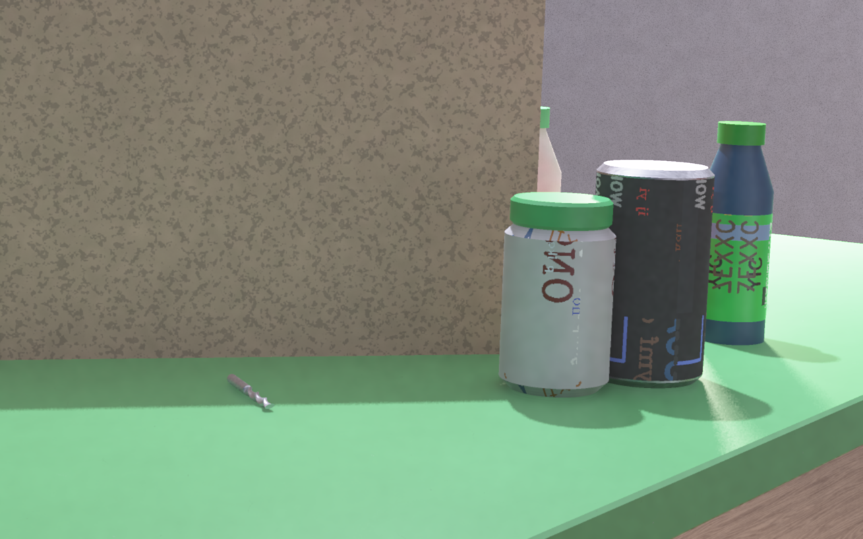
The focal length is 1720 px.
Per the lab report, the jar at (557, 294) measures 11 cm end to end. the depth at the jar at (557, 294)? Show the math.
Actual span ≈ 11.0 cm (as stated)
Edge pixels: (553, 397), (562, 193)
Span in pixels = √((562 − 553)² + (397 − 193)²) = 204 px
Distance from the camera = focal length × actual span ÷ span in pixels = 1720 × 11.0 ÷ 204 = 92.7 cm
